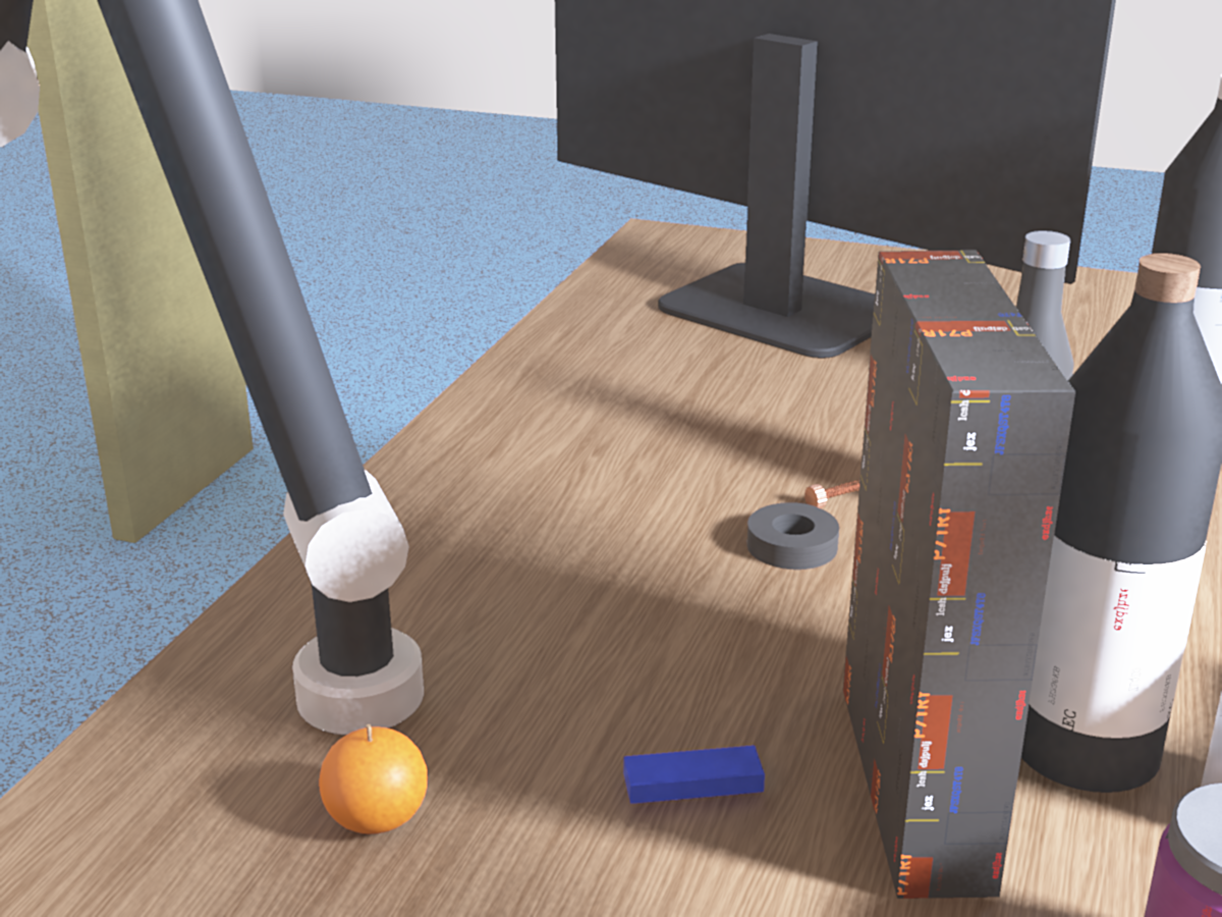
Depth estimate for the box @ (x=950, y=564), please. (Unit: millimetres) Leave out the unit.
718

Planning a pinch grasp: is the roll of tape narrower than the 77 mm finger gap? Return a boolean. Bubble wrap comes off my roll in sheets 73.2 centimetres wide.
true

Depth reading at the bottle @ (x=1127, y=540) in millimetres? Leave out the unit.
815

